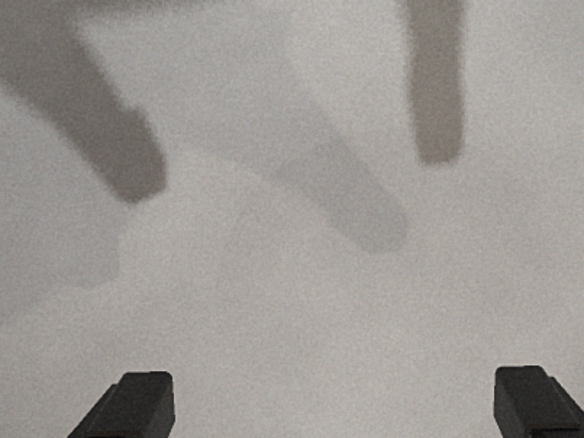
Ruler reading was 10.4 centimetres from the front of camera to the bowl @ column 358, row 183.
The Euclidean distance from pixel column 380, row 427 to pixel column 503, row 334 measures 2.7 centimetres.
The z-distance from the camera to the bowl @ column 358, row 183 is 10.4 centimetres.
